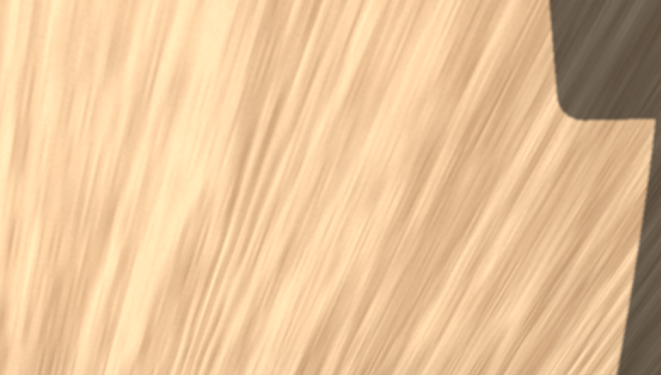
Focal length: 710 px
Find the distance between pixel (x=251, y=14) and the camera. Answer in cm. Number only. 13.1
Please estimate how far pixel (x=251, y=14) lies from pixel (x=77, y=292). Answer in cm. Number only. 7
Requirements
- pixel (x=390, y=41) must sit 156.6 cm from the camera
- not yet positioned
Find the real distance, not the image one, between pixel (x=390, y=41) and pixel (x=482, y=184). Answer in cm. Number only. 3.8
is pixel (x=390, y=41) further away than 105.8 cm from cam No.
